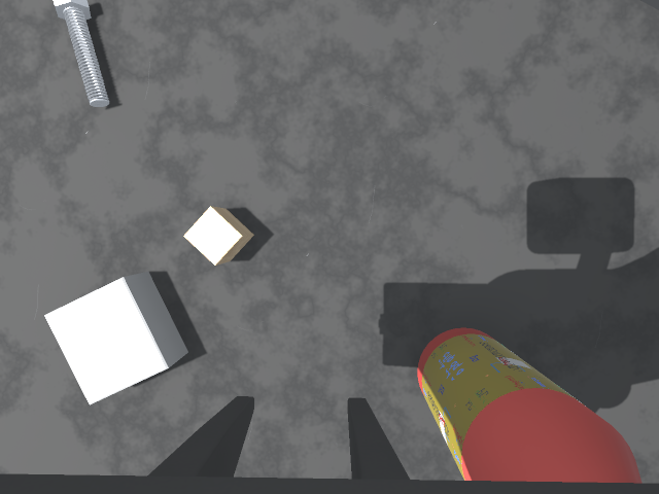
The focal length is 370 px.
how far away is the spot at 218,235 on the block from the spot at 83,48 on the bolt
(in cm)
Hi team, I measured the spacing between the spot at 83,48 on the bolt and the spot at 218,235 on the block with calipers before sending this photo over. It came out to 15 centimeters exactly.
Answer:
15
